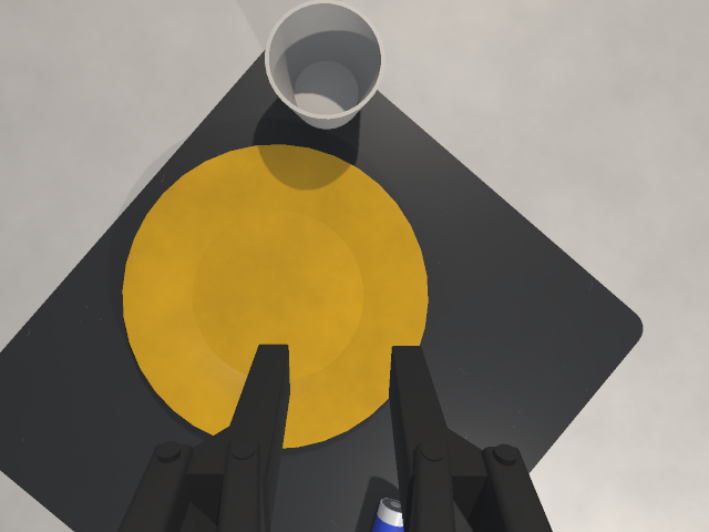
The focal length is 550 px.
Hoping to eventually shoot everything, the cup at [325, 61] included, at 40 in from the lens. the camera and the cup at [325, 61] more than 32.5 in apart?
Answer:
no
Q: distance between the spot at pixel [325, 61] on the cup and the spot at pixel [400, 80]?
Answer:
2.7 in
